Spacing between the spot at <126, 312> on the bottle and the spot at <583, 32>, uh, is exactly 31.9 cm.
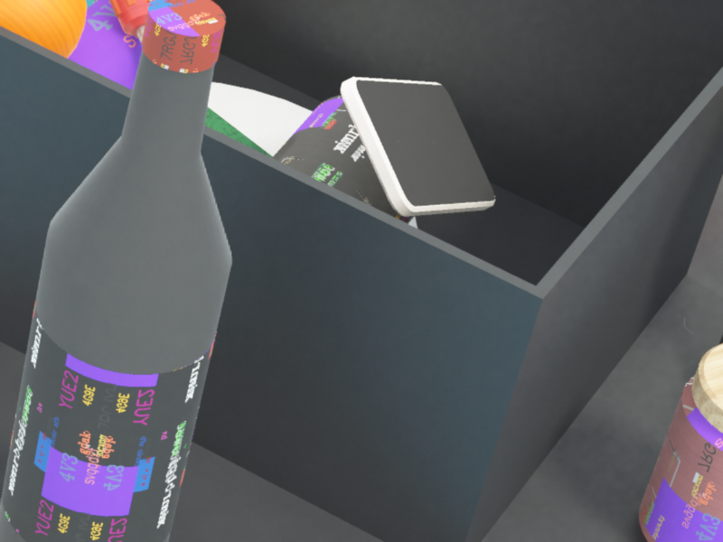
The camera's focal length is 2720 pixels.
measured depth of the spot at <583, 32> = 104 cm
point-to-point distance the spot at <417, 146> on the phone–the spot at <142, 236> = 20.5 cm
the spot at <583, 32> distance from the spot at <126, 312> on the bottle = 31.9 cm
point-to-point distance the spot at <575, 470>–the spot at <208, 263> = 23.2 cm
